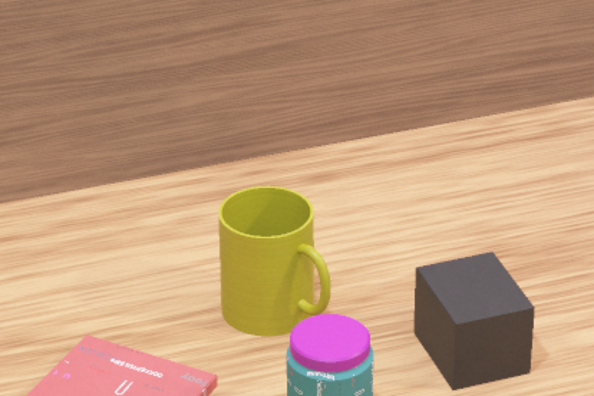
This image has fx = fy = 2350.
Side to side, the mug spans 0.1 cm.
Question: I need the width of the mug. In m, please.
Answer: 0.1 cm can't be right. It looks like about 0.1 m.

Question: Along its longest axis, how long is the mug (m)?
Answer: 0.14 m

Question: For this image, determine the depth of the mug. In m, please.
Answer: 2.2 m

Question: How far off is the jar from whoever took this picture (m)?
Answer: 2.06 m

